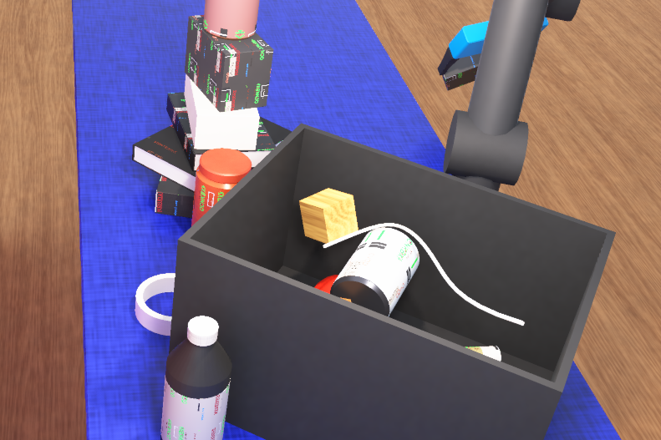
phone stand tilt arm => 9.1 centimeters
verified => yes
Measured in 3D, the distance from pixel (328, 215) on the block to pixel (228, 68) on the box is 30.2 centimeters.
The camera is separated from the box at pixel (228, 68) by 131.4 centimeters.
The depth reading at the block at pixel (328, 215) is 113.4 centimeters.
